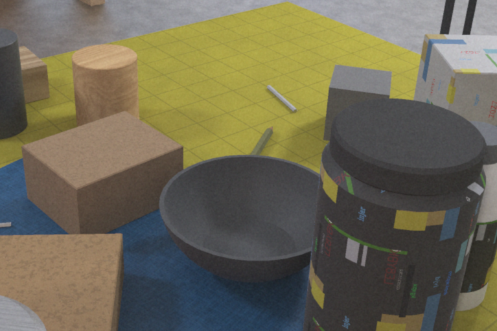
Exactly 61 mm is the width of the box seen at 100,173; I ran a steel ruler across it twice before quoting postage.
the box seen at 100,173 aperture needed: 61 mm
